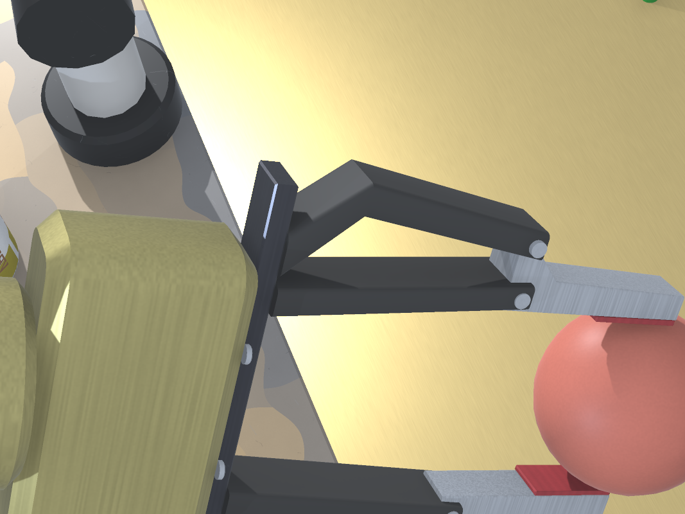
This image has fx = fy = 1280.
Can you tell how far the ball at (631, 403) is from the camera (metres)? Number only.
0.351
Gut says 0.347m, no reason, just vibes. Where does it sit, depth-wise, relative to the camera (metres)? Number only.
0.351
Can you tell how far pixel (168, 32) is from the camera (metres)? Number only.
1.902
